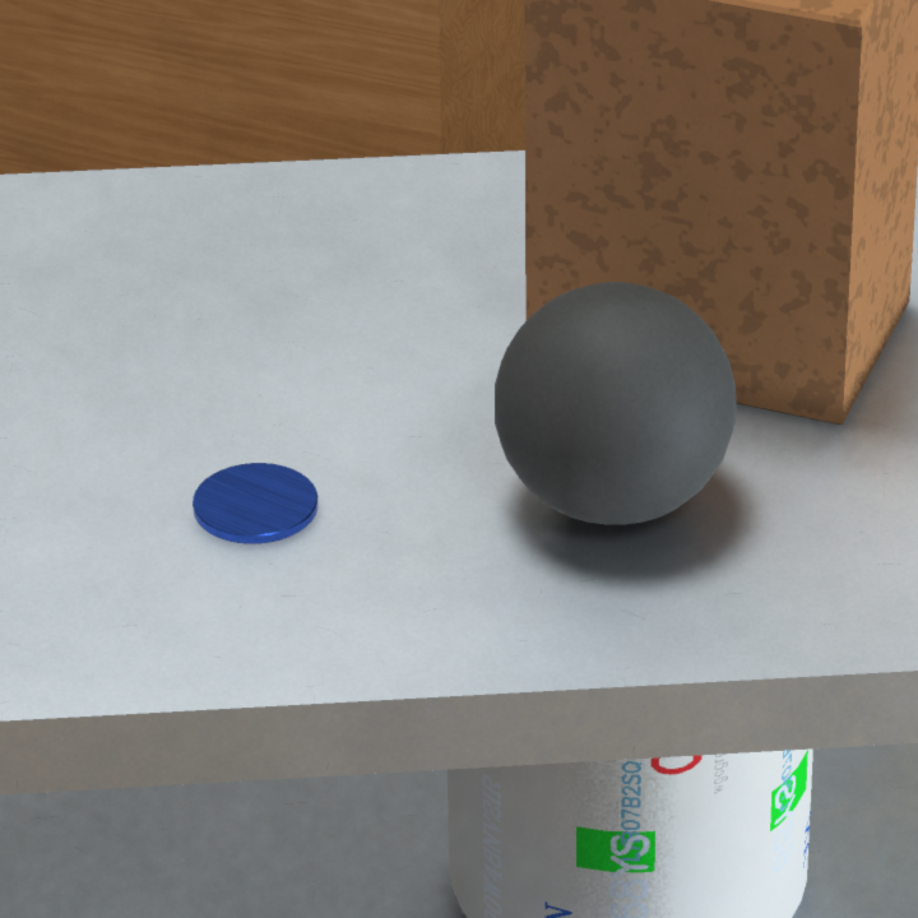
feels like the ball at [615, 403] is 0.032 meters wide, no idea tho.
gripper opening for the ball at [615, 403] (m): 0.042
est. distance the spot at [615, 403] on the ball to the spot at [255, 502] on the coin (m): 0.073
